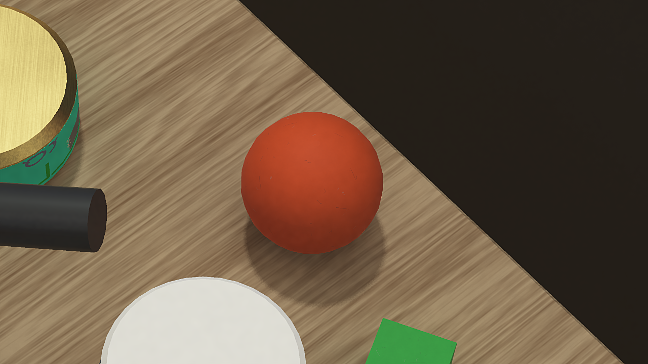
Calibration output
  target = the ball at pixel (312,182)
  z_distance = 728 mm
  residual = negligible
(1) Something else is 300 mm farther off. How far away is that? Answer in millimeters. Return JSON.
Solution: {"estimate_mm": 1028}
